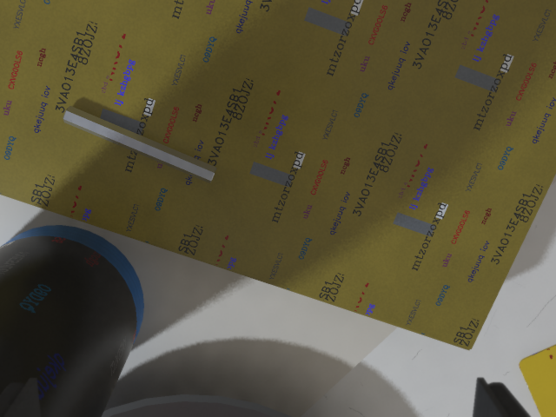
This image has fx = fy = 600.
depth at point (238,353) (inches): 10
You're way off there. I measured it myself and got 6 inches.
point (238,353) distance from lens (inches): 6
